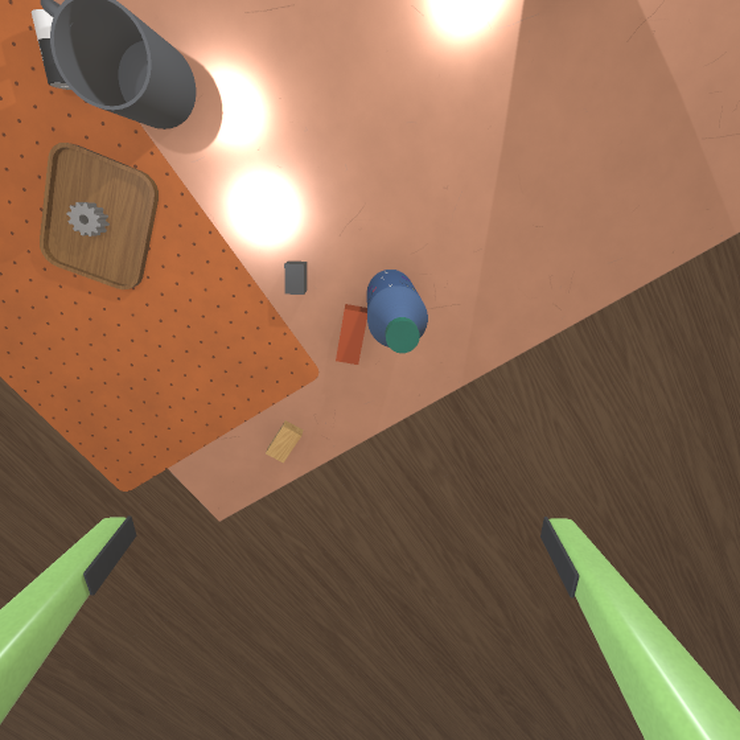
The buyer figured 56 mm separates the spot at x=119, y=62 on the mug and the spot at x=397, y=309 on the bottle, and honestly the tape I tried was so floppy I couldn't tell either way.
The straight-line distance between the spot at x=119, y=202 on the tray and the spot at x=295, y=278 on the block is 228 mm.
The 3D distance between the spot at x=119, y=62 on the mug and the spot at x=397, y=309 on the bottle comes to 408 mm.
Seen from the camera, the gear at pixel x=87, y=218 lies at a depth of 507 mm.
